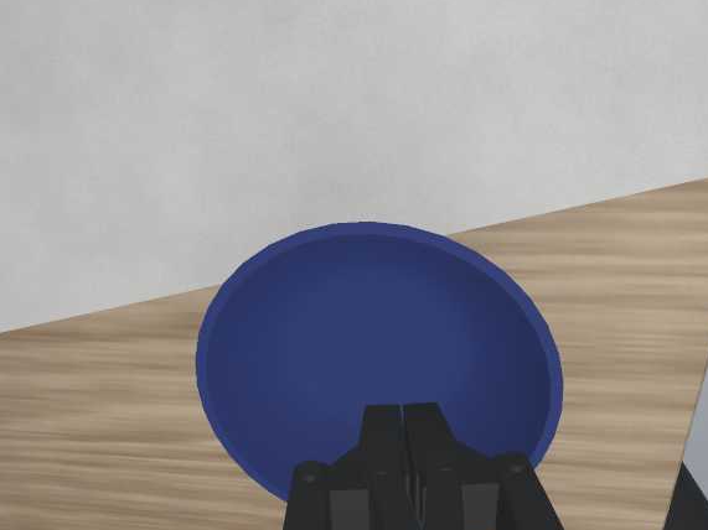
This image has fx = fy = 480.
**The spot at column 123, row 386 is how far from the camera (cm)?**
17.7 centimetres

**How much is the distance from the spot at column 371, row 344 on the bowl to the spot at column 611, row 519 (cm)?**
10.9 centimetres

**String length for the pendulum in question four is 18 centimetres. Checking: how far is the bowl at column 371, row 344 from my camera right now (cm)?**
14.8 centimetres

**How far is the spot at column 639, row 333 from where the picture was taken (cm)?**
14.1 centimetres

